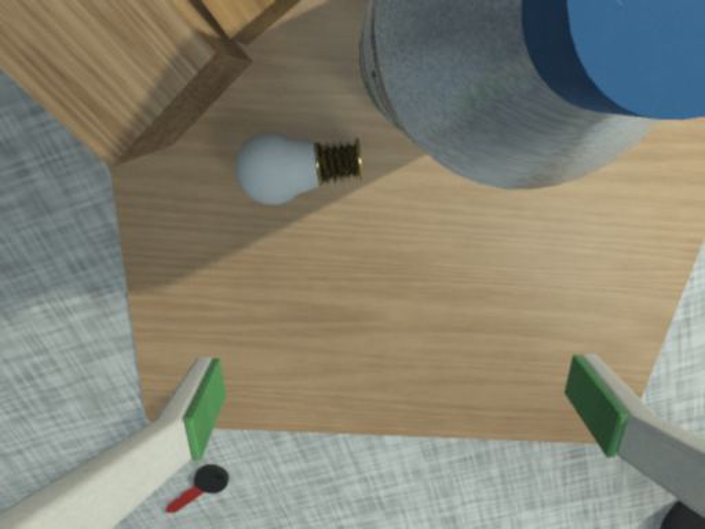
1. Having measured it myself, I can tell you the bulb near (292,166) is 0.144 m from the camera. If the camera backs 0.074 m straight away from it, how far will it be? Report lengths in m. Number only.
0.218
